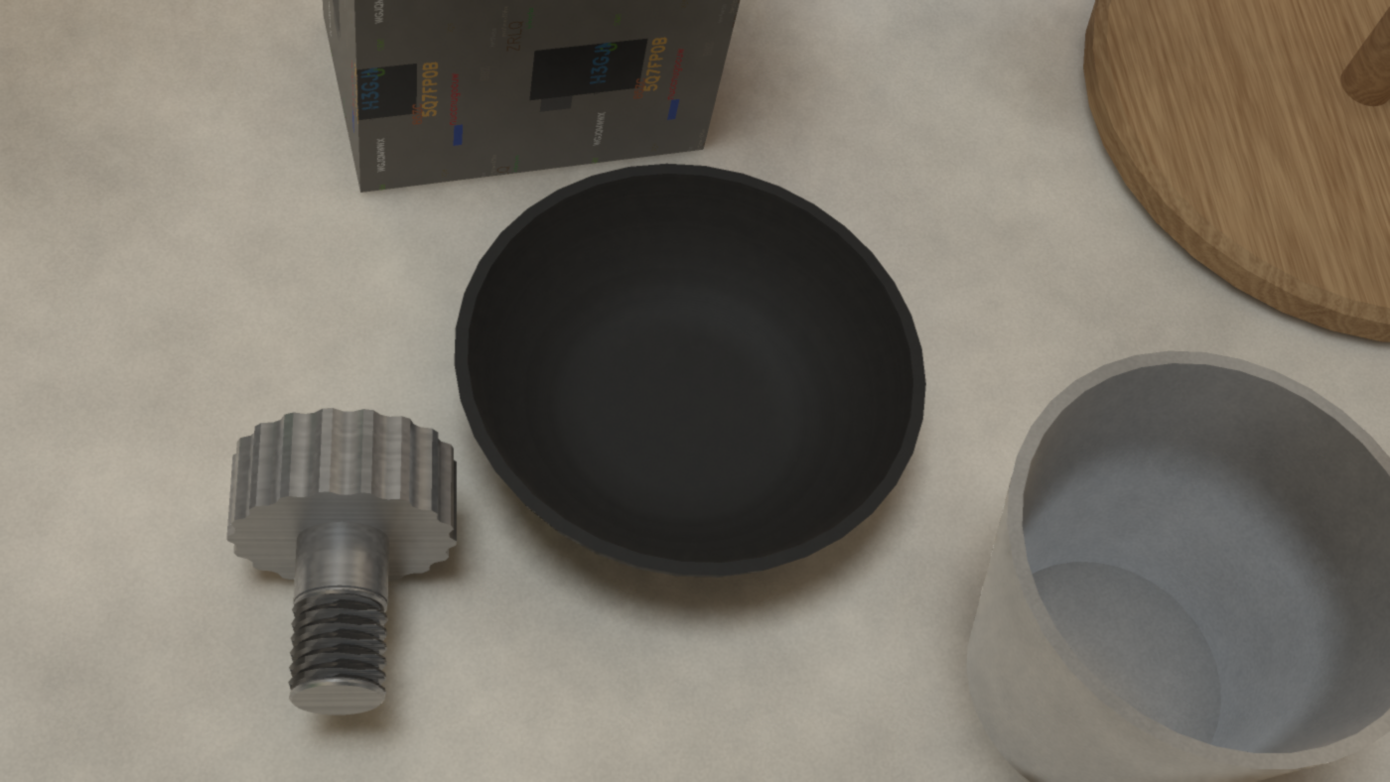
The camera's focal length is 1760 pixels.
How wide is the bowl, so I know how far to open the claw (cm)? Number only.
10.9
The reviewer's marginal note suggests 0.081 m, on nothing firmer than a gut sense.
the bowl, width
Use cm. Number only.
10.9
